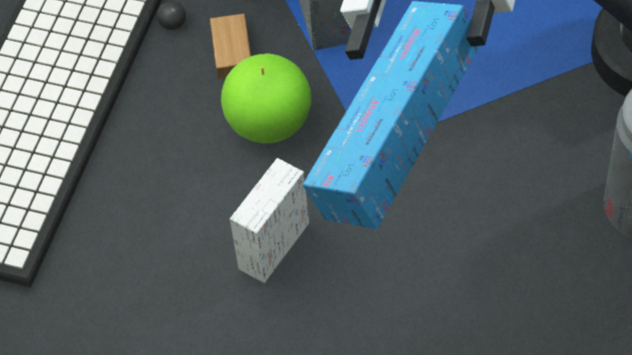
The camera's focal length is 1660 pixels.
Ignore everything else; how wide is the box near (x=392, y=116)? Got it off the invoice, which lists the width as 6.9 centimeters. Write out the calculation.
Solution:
Real size: about 6.9 cm (your figure)
So the width is 6.9 cm.
